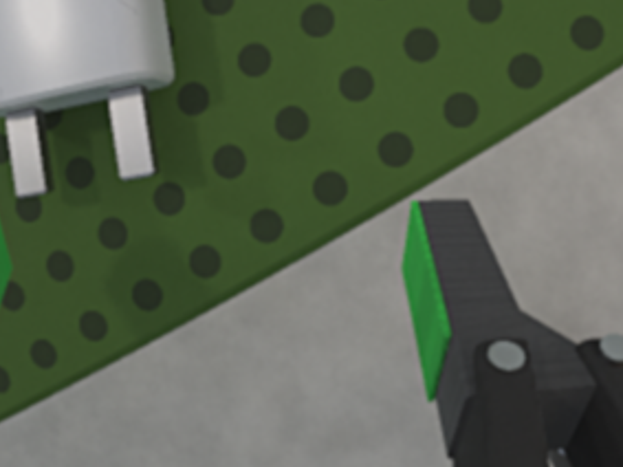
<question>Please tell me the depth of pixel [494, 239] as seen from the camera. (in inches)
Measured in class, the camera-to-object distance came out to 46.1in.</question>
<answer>46.1in.</answer>
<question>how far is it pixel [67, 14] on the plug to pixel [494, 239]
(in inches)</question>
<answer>42.2in</answer>
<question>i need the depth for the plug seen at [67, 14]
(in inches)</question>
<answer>6.2in.</answer>
